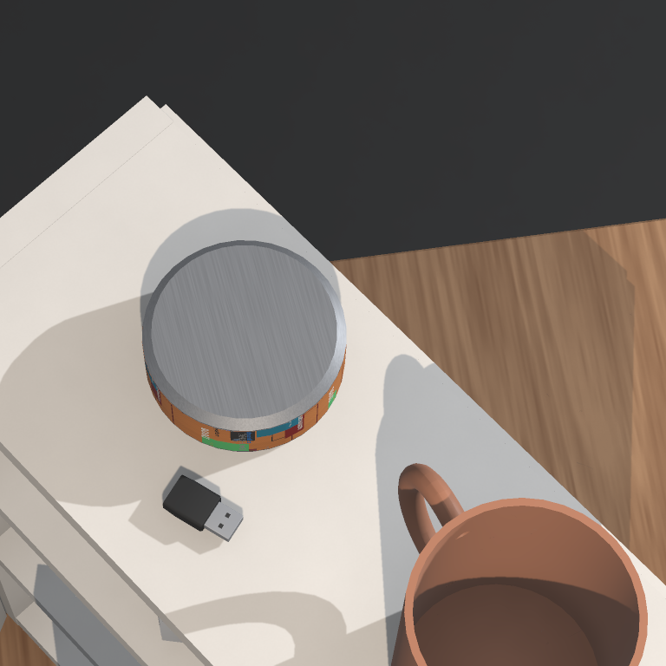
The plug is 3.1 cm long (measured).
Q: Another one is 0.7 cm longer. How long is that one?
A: 3.8 cm
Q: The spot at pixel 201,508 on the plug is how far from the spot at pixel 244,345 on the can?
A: Approximately 6.9 cm
